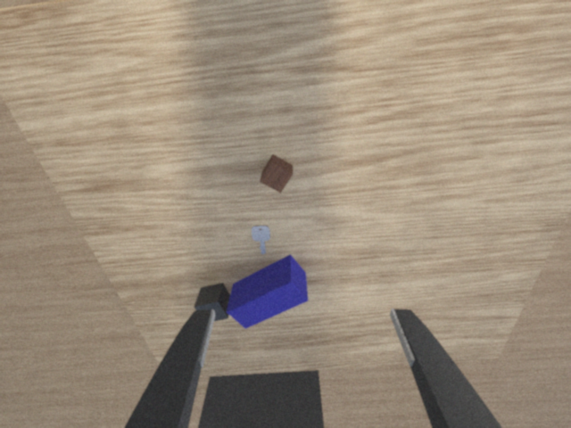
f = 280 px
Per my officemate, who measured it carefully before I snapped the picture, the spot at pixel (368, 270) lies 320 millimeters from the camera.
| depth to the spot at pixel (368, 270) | 320 millimeters |
